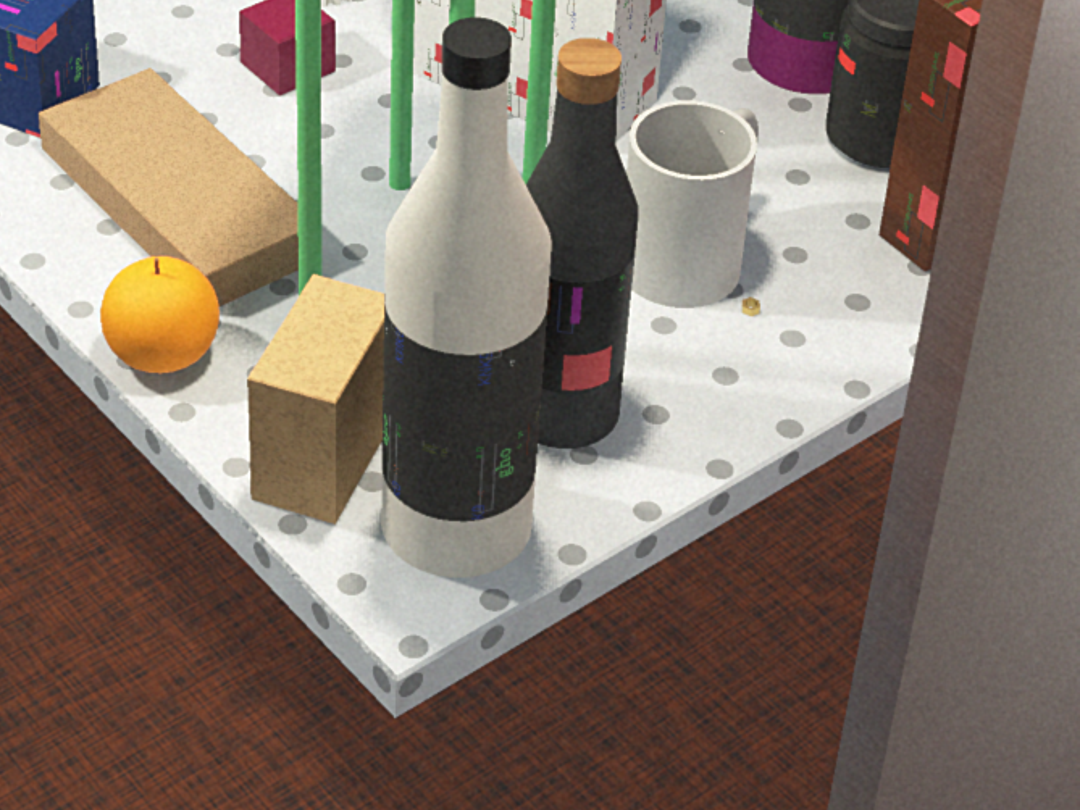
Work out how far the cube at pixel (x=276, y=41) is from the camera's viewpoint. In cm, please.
approx. 156.6 centimetres

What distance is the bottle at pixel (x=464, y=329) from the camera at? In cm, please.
approx. 119.3 centimetres

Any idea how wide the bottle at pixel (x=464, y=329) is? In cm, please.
approx. 7.4 centimetres

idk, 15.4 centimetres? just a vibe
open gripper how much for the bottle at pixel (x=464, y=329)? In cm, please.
approx. 7.4 centimetres

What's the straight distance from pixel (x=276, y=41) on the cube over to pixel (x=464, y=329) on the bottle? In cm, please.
approx. 41.9 centimetres

